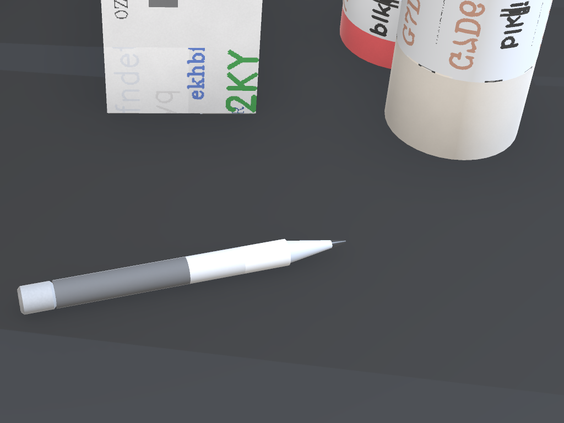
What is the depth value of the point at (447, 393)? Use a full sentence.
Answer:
Along the camera's viewing axis, the point at (447, 393) is 351 millimeters out.
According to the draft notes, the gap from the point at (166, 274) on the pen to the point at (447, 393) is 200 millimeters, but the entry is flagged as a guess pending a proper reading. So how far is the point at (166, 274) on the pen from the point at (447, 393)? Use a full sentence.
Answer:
The segment joining the point at (166, 274) on the pen and the point at (447, 393) has a length of 107 millimeters.
